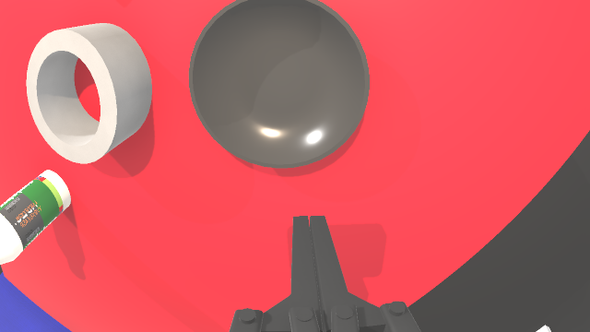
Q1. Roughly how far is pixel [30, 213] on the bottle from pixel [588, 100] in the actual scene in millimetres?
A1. 543

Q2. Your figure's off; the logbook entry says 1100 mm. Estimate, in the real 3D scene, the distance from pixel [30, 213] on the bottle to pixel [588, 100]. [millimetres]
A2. 1100

